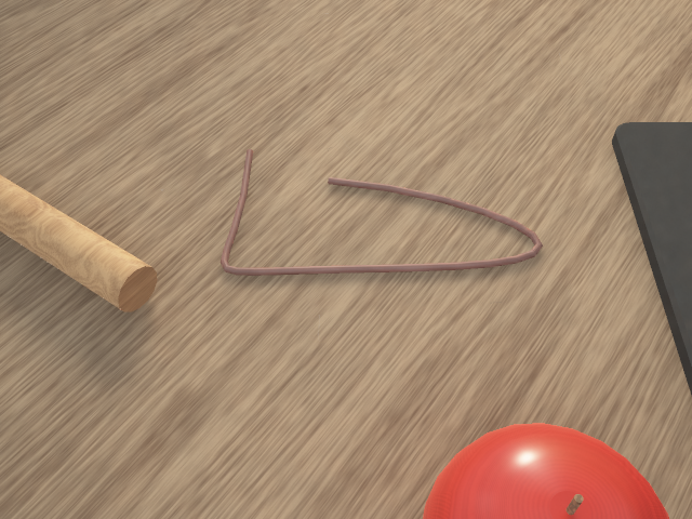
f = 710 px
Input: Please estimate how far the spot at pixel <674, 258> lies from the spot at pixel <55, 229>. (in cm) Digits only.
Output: 30.4
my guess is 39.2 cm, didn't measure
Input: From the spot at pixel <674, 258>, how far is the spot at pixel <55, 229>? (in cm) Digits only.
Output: 30.4
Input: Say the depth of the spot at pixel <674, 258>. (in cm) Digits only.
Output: 34.6
